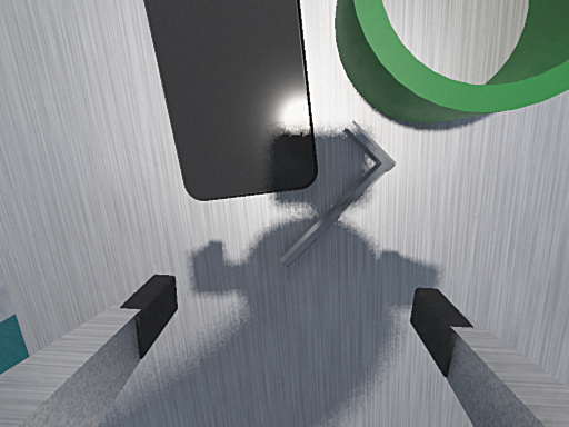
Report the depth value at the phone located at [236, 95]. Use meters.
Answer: Around 0.134 m.
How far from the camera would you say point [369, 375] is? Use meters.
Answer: Around 0.175 m.
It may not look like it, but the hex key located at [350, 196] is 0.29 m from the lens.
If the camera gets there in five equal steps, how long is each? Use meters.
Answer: 0.058 m.
